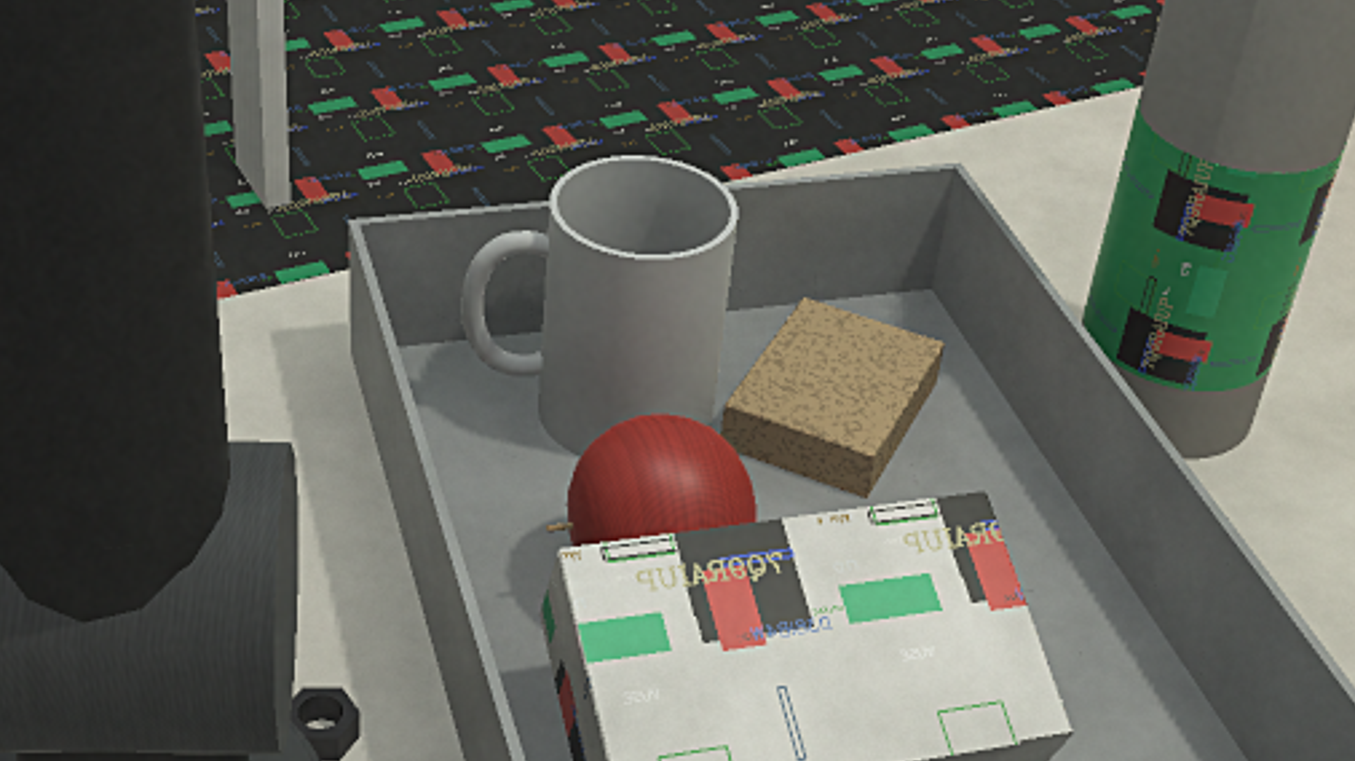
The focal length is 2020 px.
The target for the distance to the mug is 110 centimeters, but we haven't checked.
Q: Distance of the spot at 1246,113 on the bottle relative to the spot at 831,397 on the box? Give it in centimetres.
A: 21.4 centimeters
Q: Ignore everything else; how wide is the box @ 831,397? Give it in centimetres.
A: 7.6 centimeters
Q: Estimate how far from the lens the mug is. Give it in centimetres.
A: 84.7 centimeters
